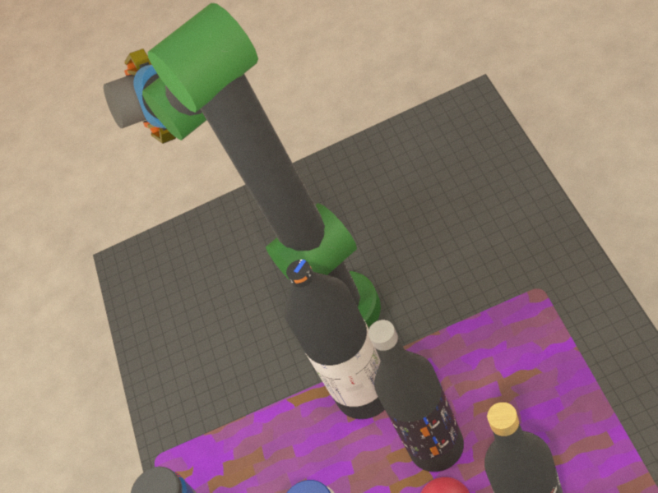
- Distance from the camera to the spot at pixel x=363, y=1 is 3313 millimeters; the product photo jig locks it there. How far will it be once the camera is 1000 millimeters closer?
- 2313 millimeters
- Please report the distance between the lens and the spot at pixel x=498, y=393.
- 1446 millimeters
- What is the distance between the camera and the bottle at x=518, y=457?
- 1134 millimeters
